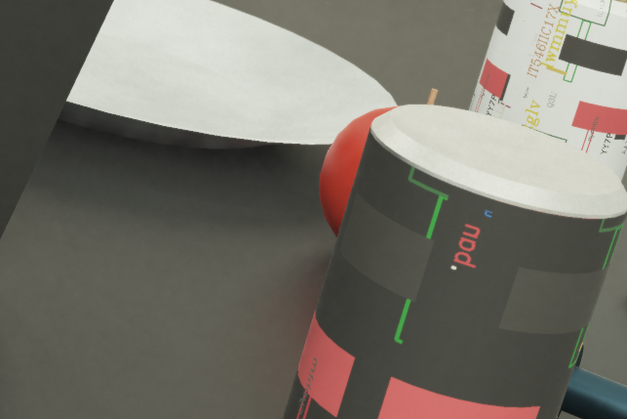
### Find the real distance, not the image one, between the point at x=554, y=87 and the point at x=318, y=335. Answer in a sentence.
Taking depth into account, the point at x=554, y=87 and the point at x=318, y=335 are 35.9 cm apart.

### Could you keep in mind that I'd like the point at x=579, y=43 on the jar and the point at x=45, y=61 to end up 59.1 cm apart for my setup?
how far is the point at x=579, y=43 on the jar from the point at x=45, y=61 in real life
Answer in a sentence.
A string stretched from the point at x=579, y=43 on the jar to the point at x=45, y=61 would measure 34.3 cm.

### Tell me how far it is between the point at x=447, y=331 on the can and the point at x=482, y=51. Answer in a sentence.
Taking depth into account, the point at x=447, y=331 on the can and the point at x=482, y=51 are 72.2 cm apart.

